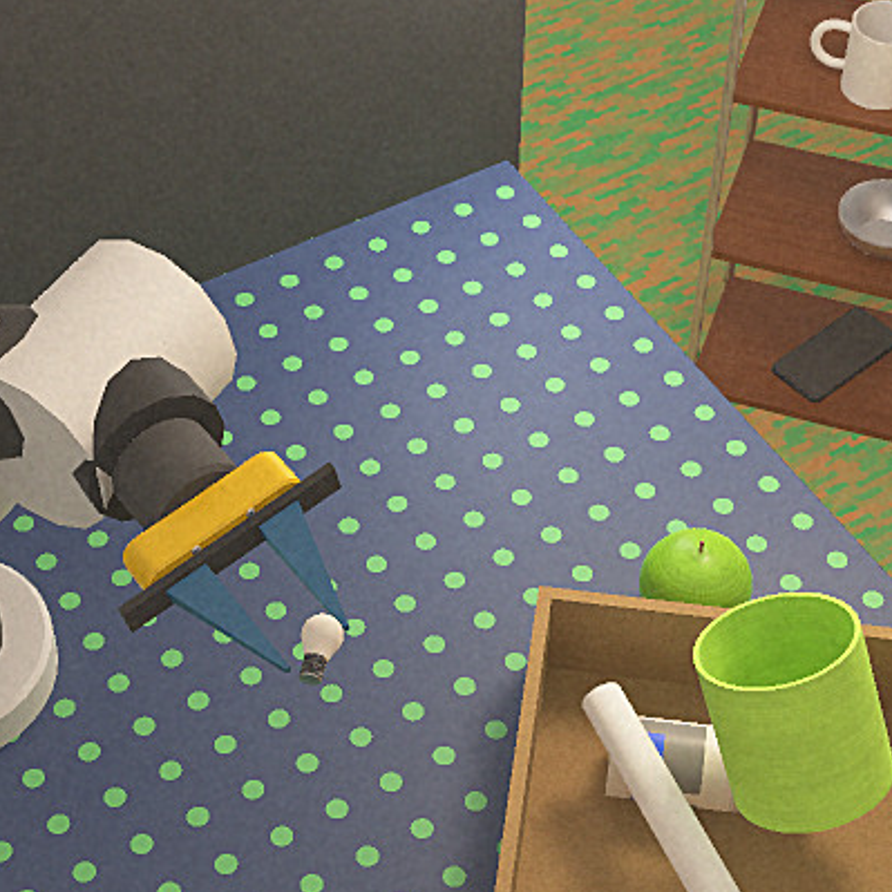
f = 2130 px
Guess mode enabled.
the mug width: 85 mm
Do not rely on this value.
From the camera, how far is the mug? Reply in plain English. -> 1126 mm or so.
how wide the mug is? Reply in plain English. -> About 87 mm across.
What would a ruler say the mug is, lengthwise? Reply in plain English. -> Maybe 131 mm.
